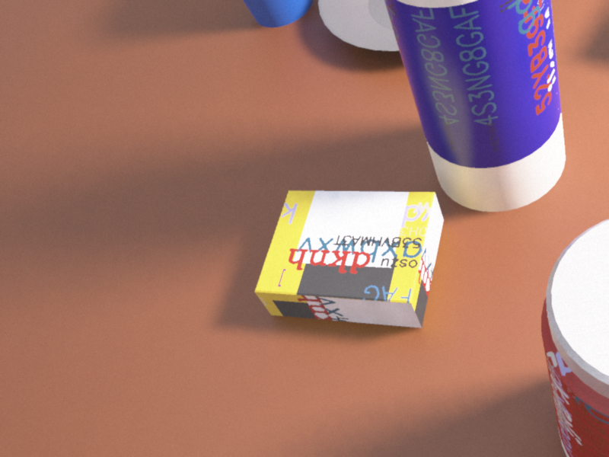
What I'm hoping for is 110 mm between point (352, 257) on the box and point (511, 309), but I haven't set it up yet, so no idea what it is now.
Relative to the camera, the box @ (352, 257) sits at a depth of 419 mm.
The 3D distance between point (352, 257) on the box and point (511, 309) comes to 89 mm.
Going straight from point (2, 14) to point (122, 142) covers 292 mm.
